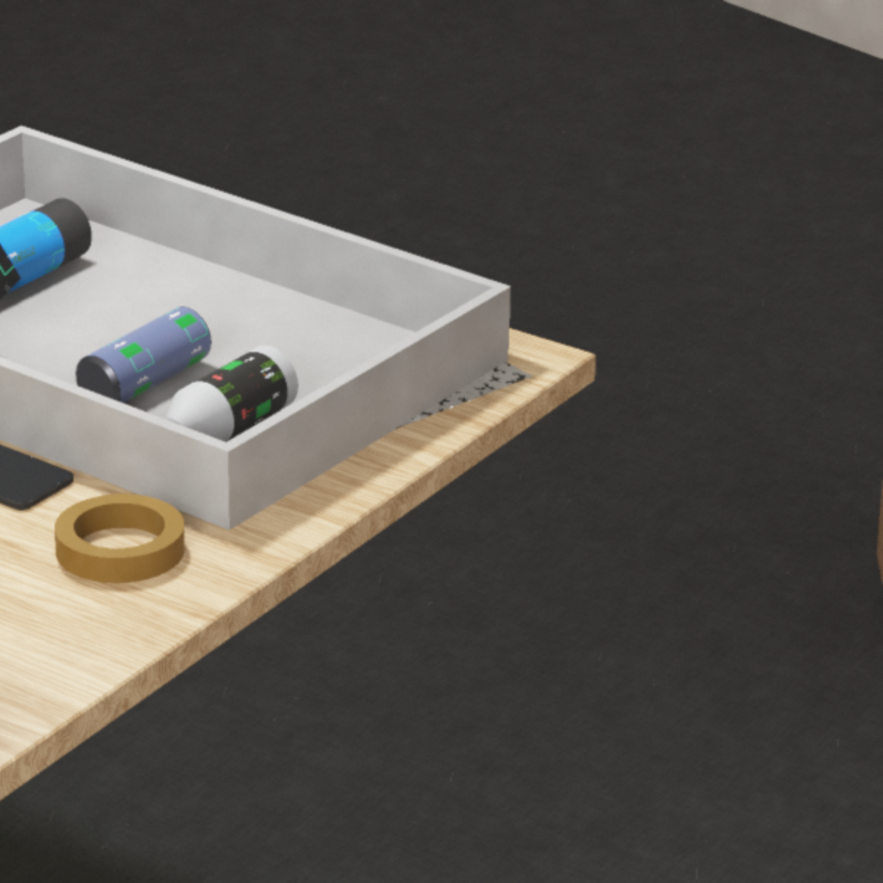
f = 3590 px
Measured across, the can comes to 0.05 meters.
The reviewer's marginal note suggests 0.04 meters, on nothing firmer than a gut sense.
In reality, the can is 0.05 meters wide.
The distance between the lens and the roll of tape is 2.92 meters.
